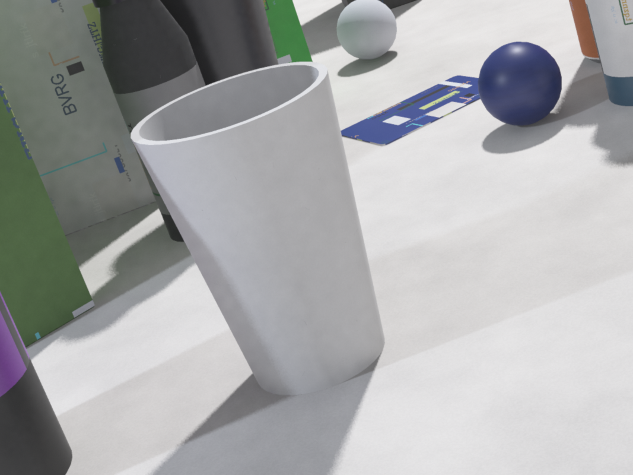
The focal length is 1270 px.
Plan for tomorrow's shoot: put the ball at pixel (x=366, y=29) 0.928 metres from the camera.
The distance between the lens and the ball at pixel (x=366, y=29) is 0.819 metres.
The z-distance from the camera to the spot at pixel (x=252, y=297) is 0.426 metres.
